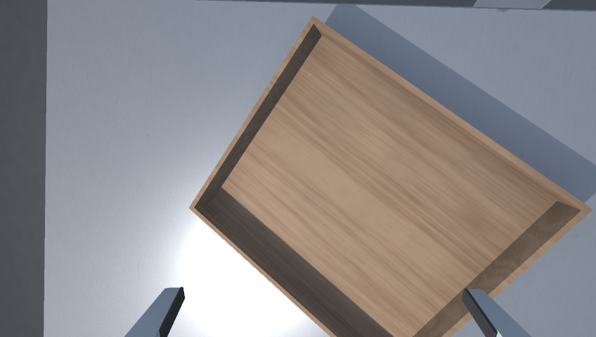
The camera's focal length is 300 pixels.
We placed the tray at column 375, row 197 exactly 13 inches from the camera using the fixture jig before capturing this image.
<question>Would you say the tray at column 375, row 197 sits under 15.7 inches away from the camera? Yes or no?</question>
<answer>yes</answer>
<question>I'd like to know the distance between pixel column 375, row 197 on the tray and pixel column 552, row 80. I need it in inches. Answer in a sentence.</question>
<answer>Taking depth into account, pixel column 375, row 197 on the tray and pixel column 552, row 80 are 7.6 inches apart.</answer>
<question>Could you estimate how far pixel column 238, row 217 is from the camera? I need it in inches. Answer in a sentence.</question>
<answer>The z-distance from the camera to pixel column 238, row 217 is 15.1 inches.</answer>
